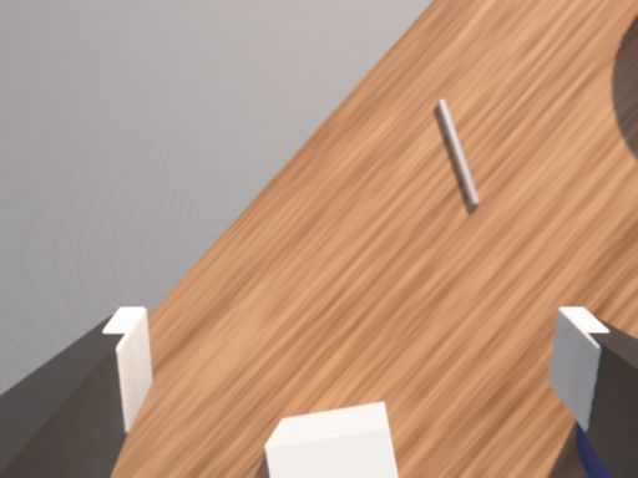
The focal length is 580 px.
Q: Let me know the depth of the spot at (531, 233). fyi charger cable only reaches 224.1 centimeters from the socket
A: The range from the camera to the spot at (531, 233) is 22.7 centimeters.
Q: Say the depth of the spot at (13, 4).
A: The spot at (13, 4) is at a depth of 121.2 centimeters.
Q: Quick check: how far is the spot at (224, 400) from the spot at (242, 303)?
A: The straight-line distance between the spot at (224, 400) and the spot at (242, 303) is 3.9 centimeters.
